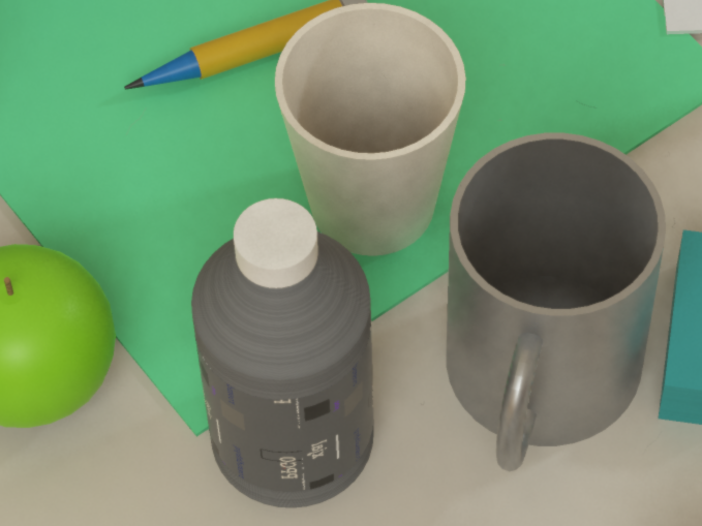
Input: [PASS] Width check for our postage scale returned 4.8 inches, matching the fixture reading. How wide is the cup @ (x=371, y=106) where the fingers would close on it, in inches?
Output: 2.8
